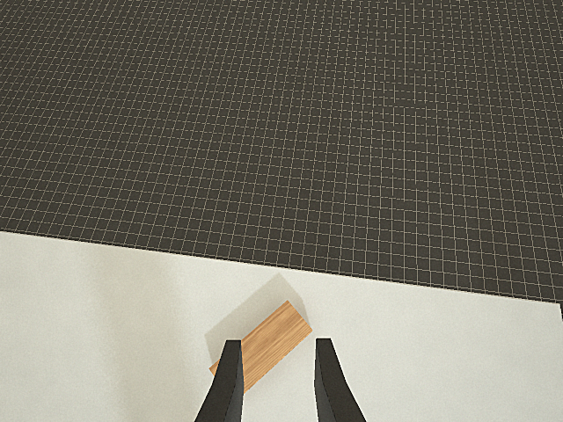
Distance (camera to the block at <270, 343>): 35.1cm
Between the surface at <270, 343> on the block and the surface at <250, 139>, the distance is 110.5cm.
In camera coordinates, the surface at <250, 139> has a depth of 136.9cm.
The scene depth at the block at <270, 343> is 35.1cm.
